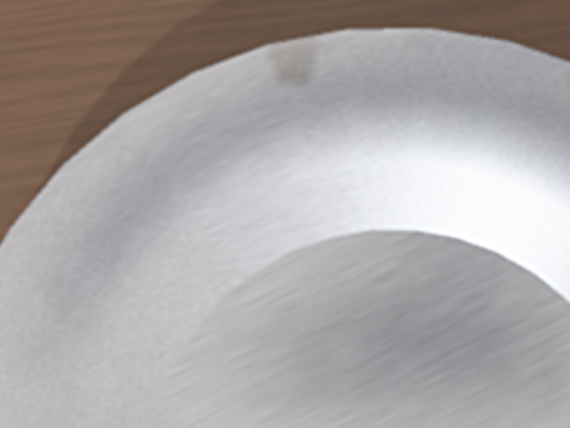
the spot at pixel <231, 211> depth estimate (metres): 0.226
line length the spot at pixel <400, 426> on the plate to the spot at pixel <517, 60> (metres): 0.096
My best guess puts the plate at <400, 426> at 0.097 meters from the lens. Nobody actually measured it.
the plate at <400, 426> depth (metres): 0.222
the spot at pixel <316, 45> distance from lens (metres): 0.211
